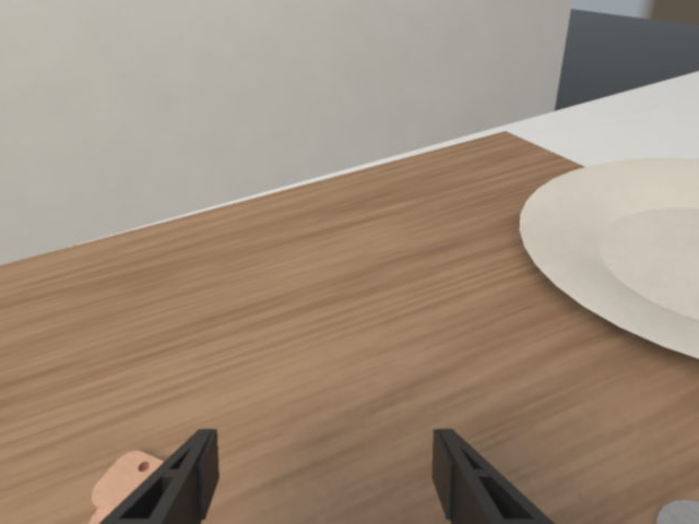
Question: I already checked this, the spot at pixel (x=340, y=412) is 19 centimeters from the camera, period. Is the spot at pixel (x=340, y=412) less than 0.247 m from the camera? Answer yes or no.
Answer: yes

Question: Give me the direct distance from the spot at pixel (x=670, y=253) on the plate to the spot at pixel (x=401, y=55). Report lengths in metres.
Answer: 0.526 m

